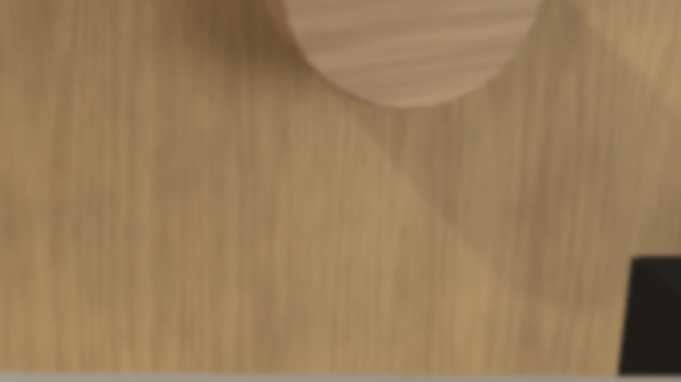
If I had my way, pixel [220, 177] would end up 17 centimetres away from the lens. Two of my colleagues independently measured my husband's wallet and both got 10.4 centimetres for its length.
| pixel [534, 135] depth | 25.4 centimetres |
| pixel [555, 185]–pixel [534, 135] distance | 1.5 centimetres |
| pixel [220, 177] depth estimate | 24.2 centimetres |
